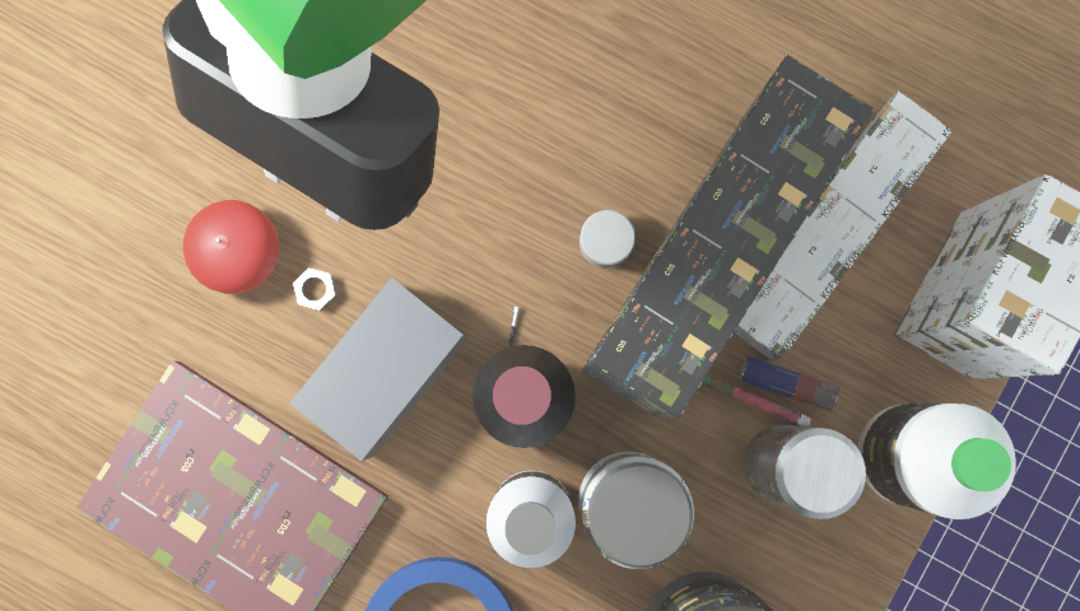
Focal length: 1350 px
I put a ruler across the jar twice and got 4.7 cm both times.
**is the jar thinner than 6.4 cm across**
yes

